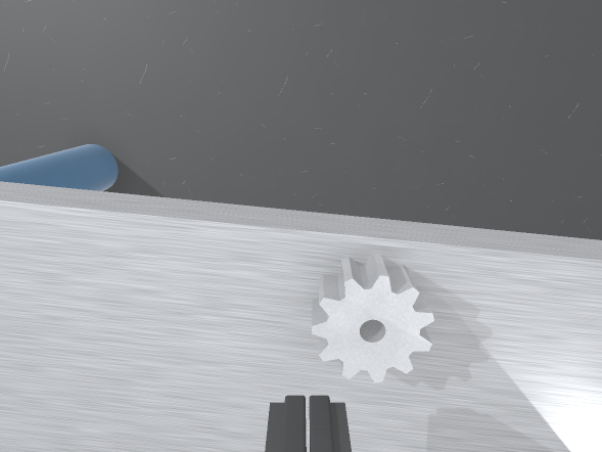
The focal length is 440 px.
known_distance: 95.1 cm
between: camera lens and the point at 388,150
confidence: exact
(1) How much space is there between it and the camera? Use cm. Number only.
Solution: 95.1
